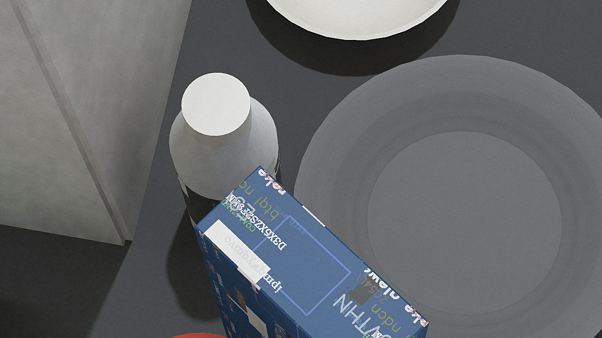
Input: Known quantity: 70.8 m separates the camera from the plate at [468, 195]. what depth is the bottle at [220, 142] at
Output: approx. 59 centimetres
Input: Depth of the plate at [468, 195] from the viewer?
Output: About 70.8 centimetres, going by the photo. Is 70.8 m a typo?
